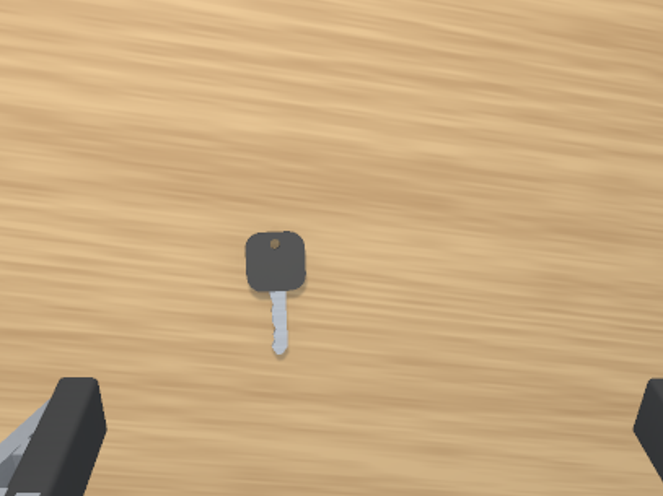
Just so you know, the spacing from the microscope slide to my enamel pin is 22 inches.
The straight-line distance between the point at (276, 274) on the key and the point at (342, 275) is 1.1 inches.
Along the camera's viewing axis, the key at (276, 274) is 10.5 inches out.
